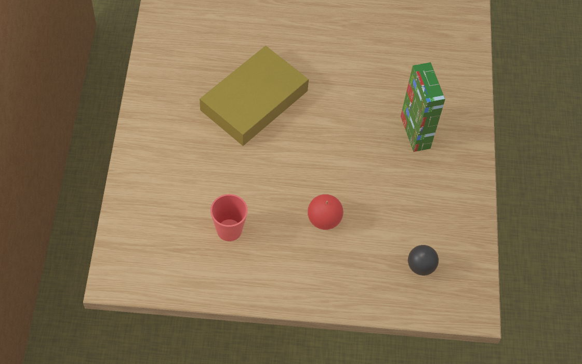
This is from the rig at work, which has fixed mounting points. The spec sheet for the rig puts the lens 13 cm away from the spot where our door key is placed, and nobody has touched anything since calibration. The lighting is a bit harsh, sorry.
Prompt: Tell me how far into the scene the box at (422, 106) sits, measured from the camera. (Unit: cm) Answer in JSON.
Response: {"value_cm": 194}

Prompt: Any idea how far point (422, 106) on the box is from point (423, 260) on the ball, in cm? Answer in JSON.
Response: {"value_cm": 29}

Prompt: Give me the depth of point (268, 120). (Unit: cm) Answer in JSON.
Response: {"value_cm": 206}

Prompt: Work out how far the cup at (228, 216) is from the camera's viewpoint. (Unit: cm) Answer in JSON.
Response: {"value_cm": 195}

